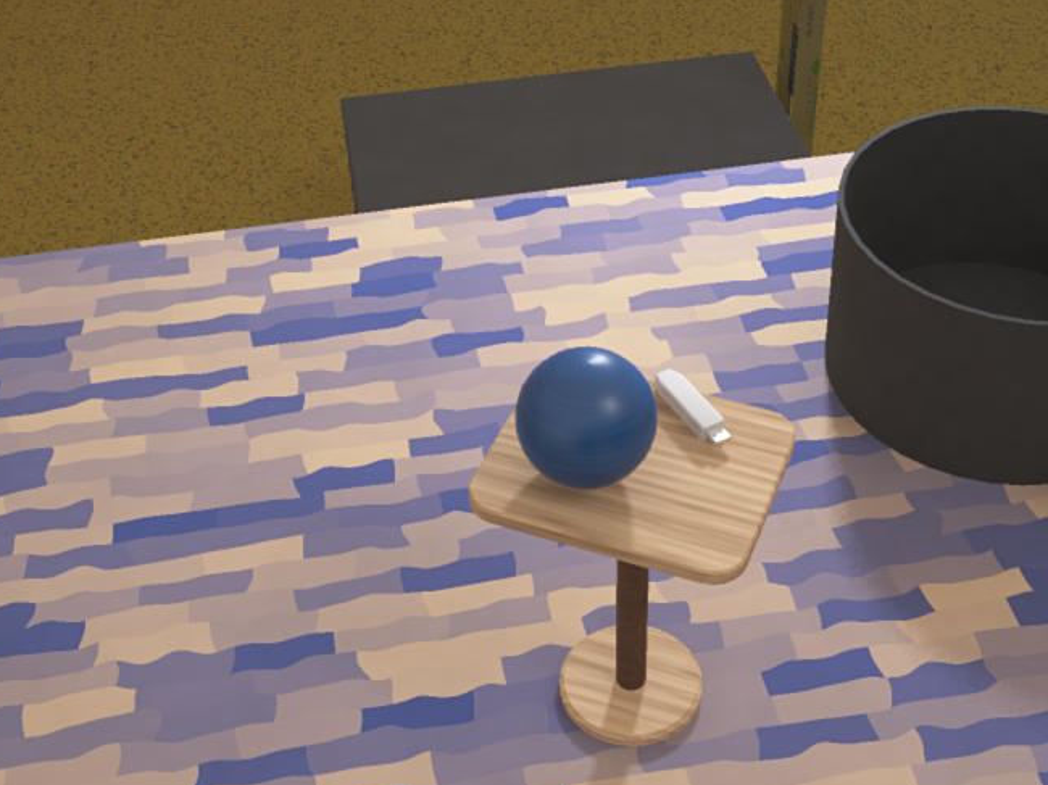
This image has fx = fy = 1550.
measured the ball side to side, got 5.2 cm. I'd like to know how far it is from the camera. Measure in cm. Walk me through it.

Physical size = 5.2 cm, as given
Endpoints: (515, 418), (657, 418)
Apparent size = 657 - 515 = 142 px
Depth = focal length · physical size / apparent size = 1550 · 5.2 / 142 = 56.8 cm
